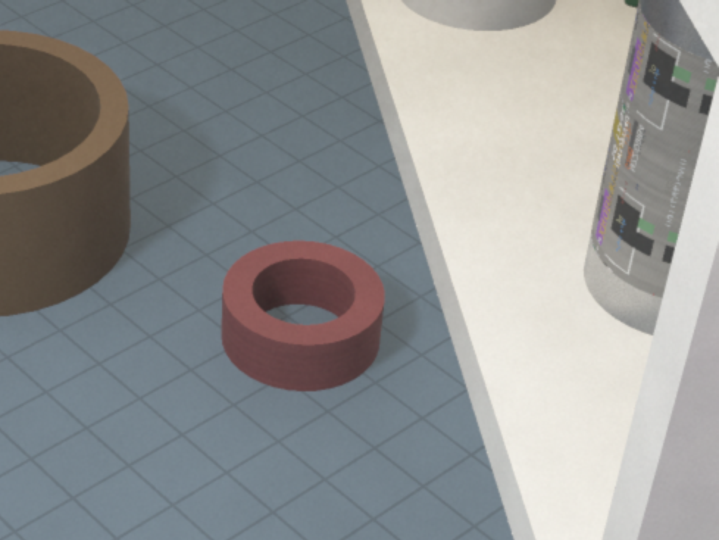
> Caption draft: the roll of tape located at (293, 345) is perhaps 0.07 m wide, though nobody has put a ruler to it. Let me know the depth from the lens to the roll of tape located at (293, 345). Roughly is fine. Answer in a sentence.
Along the camera's viewing axis, the roll of tape located at (293, 345) is 0.51 m out.
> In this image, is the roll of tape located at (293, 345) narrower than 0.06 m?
Yes
